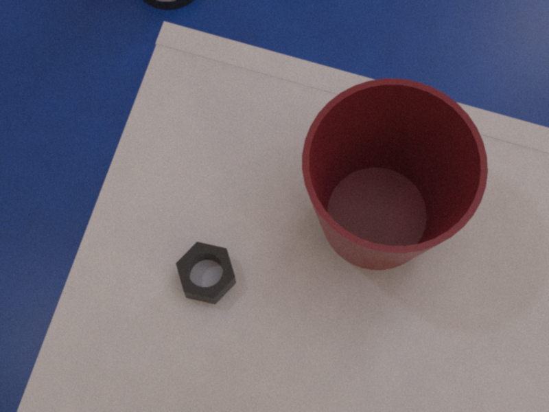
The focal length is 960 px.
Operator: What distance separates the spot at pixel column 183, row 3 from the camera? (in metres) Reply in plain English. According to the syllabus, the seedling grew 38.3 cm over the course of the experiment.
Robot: 0.825m or so.
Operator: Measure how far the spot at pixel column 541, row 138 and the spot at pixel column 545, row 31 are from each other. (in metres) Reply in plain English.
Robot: My estimate is 0.359m.
